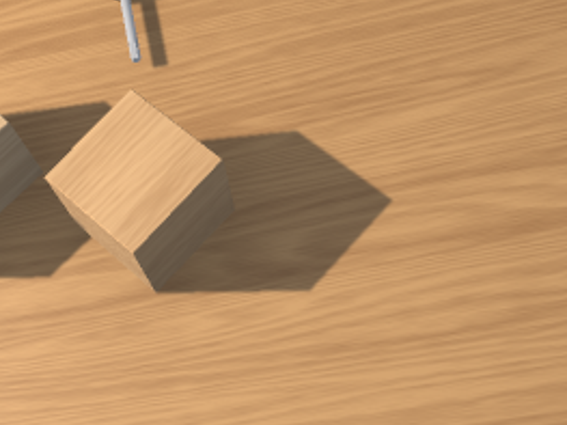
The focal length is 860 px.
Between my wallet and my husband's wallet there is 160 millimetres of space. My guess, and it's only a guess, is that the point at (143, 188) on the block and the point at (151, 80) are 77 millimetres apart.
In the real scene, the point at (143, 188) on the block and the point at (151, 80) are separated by 106 millimetres, point to point.
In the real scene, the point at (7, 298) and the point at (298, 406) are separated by 153 millimetres, point to point.
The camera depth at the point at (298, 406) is 393 millimetres.
